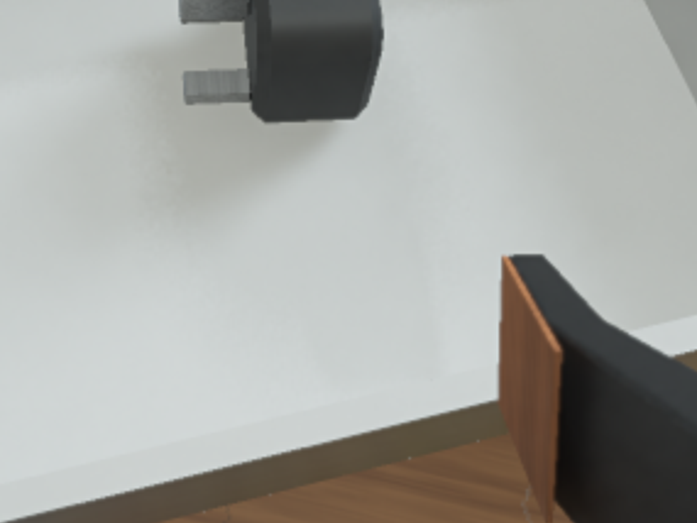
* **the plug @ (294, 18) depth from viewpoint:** 208 millimeters.
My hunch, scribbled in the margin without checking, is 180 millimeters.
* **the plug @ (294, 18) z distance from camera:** 208 millimeters.
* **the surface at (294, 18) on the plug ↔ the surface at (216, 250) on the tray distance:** 53 millimeters.
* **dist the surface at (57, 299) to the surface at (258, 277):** 42 millimeters.
